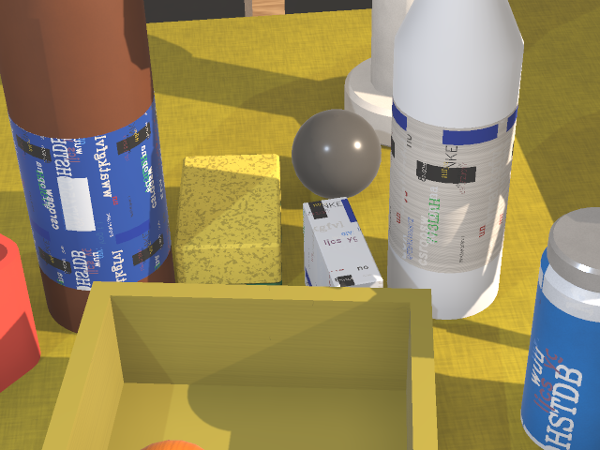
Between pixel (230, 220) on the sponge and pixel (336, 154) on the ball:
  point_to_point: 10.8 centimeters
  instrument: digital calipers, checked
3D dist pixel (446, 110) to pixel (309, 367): 19.8 centimeters
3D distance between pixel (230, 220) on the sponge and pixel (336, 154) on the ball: 10.8 centimeters
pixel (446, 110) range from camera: 76.6 centimeters
